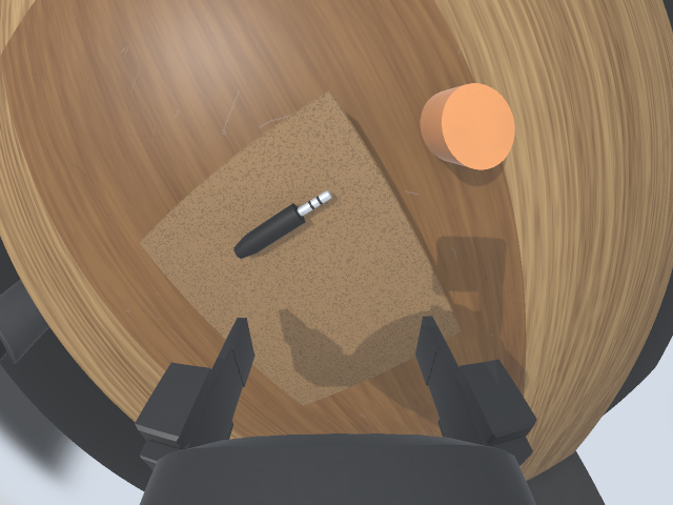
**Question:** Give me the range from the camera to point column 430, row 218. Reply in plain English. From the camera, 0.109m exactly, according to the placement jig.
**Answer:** The depth of point column 430, row 218 is 0.109m.

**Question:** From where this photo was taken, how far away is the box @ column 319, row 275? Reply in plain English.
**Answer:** The scene depth at the box @ column 319, row 275 is 0.093m.

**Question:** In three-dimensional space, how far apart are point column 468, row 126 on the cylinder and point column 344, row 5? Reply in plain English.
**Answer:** A straight line from point column 468, row 126 on the cylinder to point column 344, row 5 would be 0.064m long.

